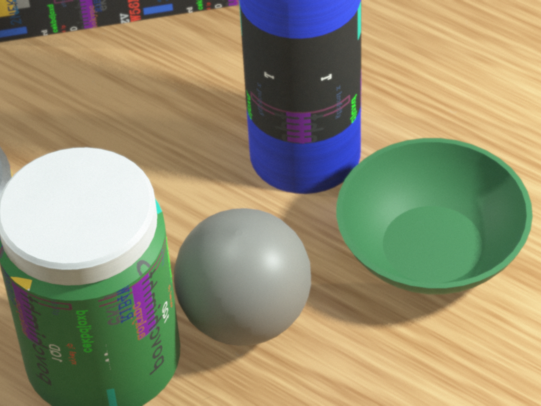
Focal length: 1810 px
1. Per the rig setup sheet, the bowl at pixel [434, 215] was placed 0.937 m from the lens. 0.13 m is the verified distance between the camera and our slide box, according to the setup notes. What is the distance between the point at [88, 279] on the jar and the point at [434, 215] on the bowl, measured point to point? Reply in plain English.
Straight line: 0.225 m.
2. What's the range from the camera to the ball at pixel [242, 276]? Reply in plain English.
0.845 m.
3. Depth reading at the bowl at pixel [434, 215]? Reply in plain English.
The answer is 0.937 m.
